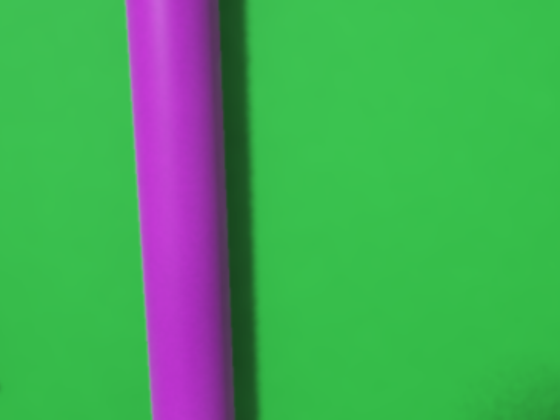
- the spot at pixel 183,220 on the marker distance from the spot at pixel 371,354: 4 cm
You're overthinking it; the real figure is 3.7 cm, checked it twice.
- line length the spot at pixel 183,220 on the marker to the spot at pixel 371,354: 3.7 cm
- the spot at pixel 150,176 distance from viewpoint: 9.3 cm
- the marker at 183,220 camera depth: 9.3 cm
